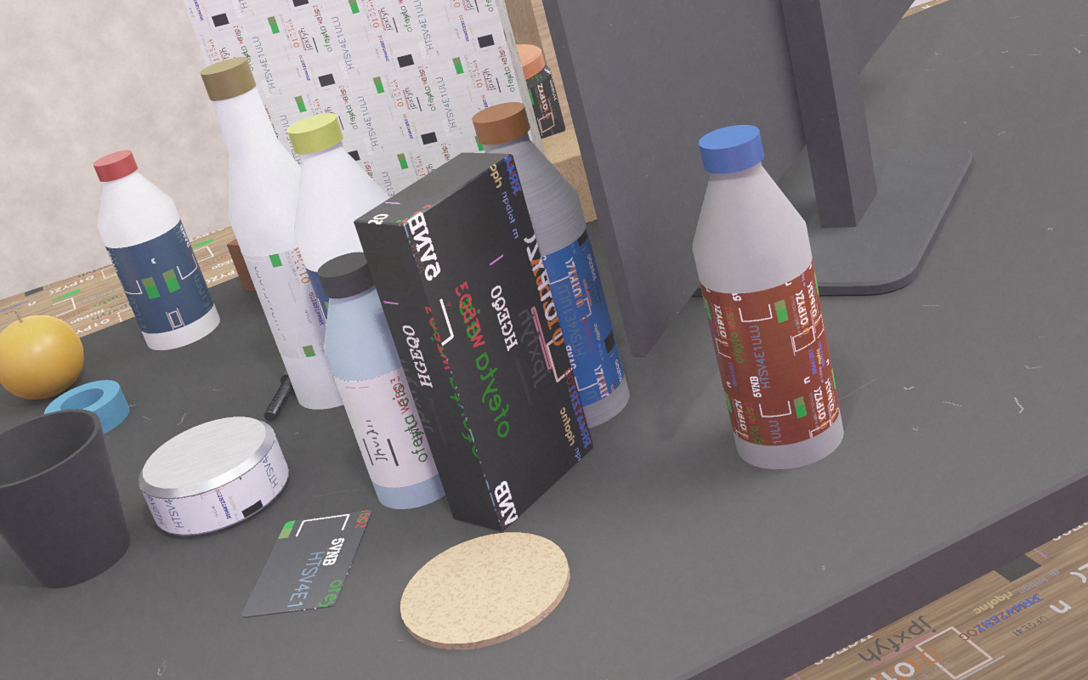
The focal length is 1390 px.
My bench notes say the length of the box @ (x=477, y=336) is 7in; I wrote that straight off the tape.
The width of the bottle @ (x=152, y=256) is 2in.
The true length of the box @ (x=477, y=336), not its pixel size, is 7in.
